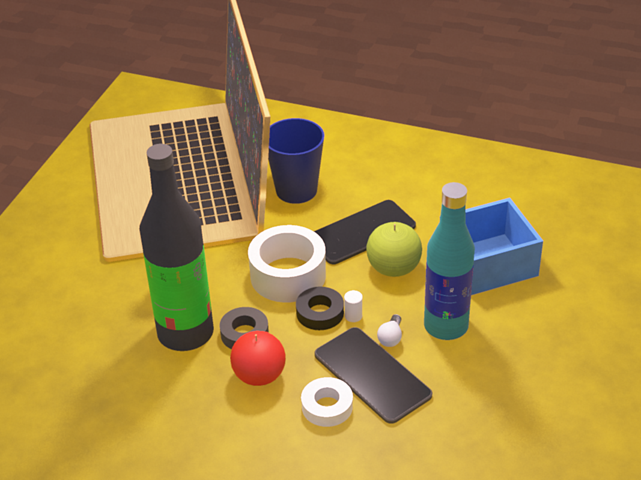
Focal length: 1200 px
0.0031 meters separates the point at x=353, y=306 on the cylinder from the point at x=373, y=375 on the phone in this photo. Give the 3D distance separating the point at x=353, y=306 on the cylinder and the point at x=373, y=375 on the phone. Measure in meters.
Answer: 0.0031 meters can't be right. It looks like about 0.11 meters.
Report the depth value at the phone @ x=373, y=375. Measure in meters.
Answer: 1.52 meters
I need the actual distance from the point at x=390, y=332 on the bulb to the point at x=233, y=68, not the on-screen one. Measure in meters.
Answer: 0.53 meters
